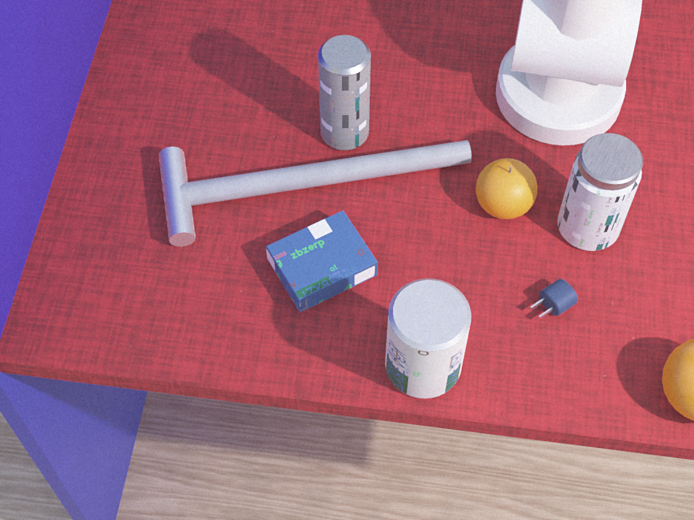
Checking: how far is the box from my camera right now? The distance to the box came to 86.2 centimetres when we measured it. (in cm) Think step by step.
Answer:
Distance from the camera ~ 86.2 cm (given)
So the depth is 86.2 cm.
